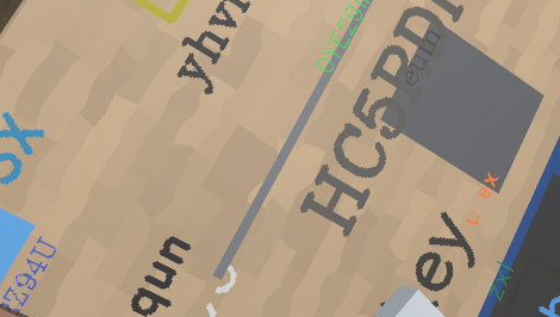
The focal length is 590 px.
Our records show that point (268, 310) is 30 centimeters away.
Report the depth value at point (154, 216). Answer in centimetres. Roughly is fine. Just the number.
29
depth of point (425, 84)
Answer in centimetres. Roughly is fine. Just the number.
33
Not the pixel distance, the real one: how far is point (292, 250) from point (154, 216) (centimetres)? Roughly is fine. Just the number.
7
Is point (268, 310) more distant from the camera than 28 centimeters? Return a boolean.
true
